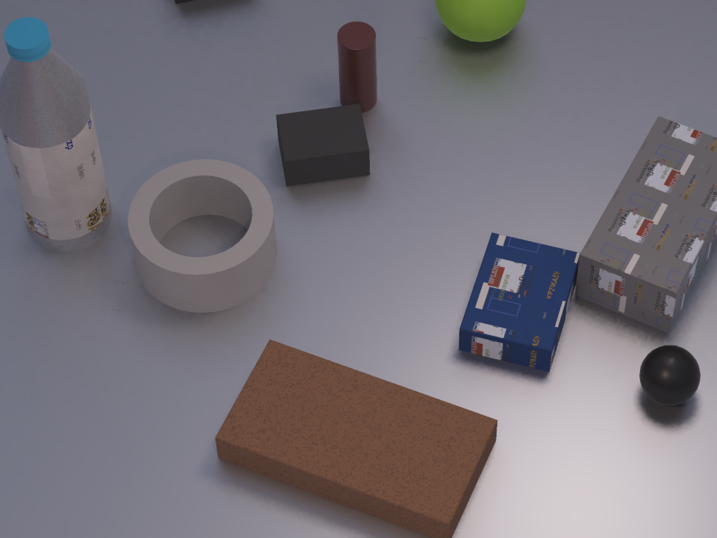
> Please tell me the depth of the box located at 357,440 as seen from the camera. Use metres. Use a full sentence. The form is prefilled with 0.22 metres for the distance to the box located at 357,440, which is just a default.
The distance between the lens and the box located at 357,440 is 1.33 meters.
